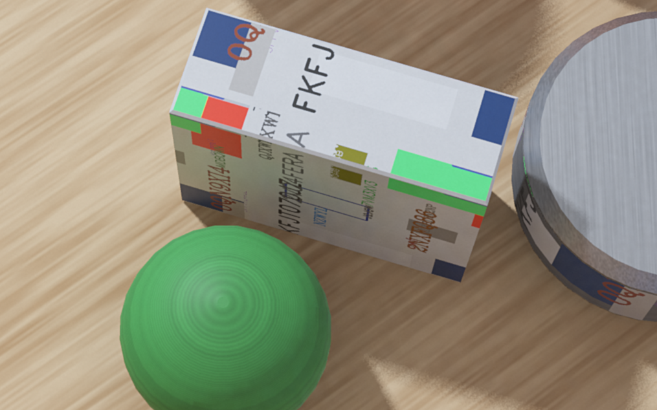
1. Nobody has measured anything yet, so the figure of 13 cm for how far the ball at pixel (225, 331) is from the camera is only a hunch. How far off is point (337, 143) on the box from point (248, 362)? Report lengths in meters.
0.06
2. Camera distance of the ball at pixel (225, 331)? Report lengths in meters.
0.457
